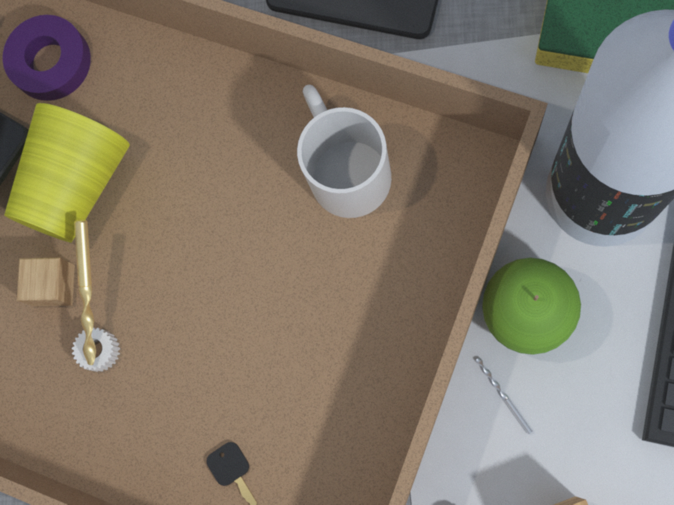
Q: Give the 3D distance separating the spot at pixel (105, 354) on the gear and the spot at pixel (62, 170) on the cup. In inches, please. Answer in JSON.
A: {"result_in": 5.8}
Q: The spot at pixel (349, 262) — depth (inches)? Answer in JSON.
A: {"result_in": 30.4}
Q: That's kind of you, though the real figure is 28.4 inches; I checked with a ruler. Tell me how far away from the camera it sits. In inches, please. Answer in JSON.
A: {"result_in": 28.4}
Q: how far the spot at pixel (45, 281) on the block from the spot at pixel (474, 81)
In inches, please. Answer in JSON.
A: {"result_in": 13.4}
